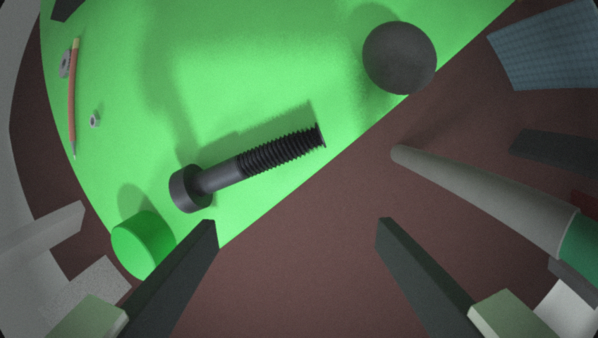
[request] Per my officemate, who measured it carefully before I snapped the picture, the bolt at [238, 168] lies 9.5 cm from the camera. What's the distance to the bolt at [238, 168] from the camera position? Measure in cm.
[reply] 9.5 cm
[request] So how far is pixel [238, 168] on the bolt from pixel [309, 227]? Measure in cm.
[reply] 81.6 cm
